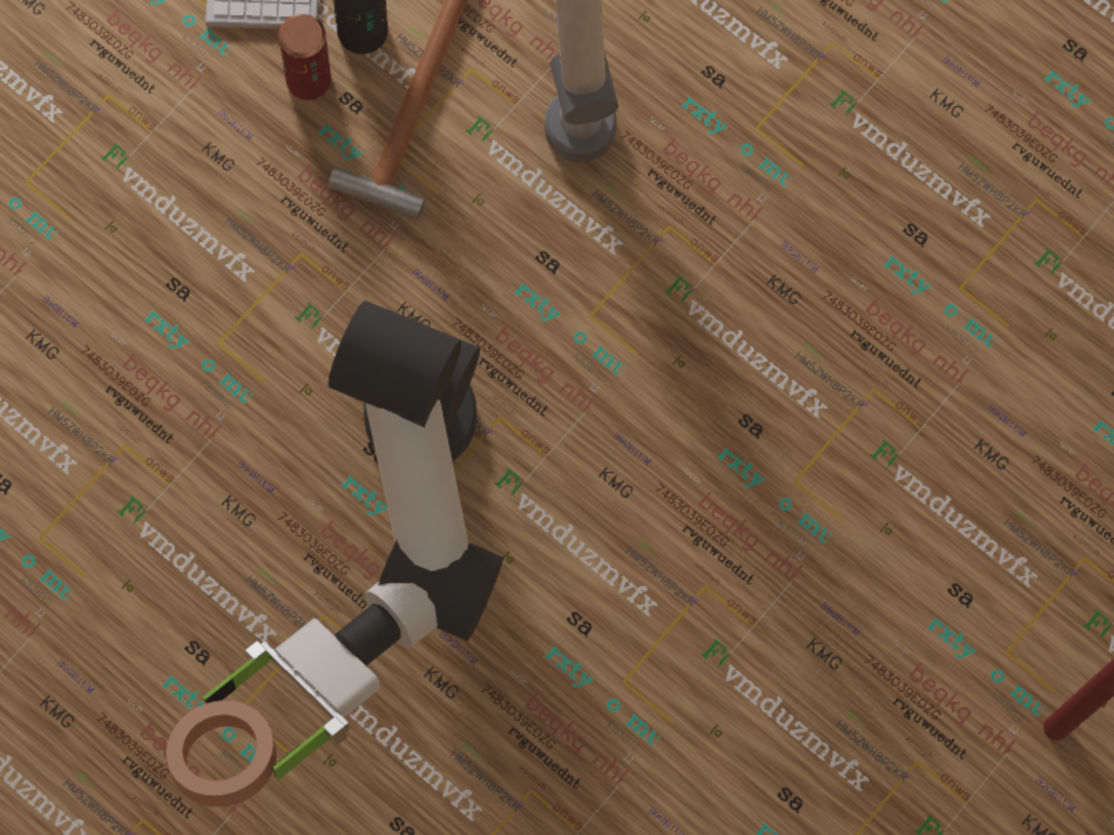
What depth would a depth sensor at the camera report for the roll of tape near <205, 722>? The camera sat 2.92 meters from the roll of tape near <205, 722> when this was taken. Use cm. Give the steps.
Depth = 292.0 cm (given)
No estimate is needed, so the answer is 292.0 cm.
